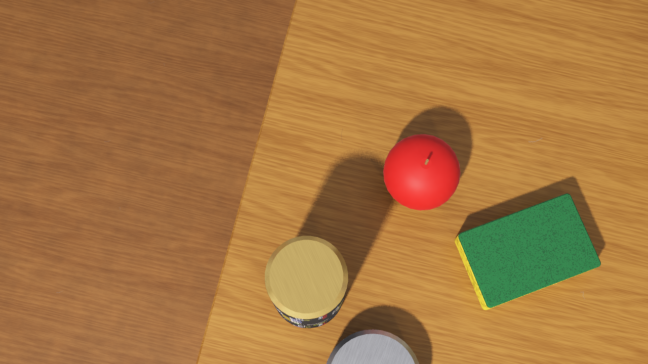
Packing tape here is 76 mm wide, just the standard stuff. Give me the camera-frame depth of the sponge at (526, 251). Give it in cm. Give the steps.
Physical size ~ 11.4 cm
Edges: (468, 273), (585, 228)
Apparent size = sqrt((585 - 468)**2 + (273 - 228)**2) = 125 px
Focal length ~ 840 px
Depth = focal length * physical size / apparent size = 840 * 11.4 / 125 = 76.6 cm
